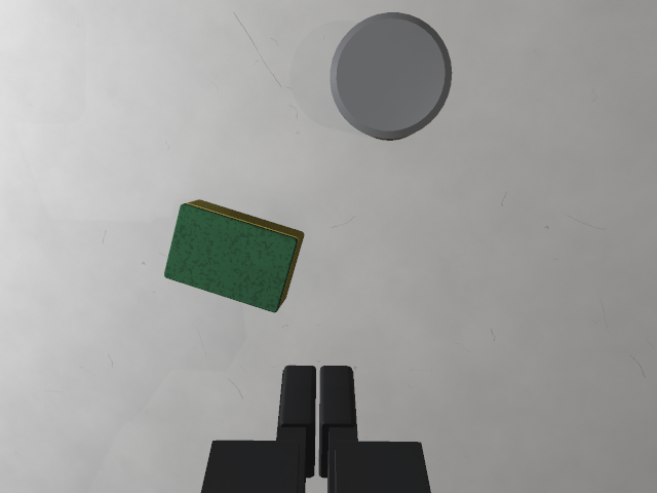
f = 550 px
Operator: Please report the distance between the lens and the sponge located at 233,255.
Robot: approx. 41 cm
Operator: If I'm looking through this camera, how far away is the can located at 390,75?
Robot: approx. 29.3 cm
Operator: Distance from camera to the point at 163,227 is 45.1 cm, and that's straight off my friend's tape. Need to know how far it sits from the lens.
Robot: 45.1 cm
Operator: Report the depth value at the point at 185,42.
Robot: approx. 42.2 cm
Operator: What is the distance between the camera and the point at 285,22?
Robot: approx. 41.1 cm
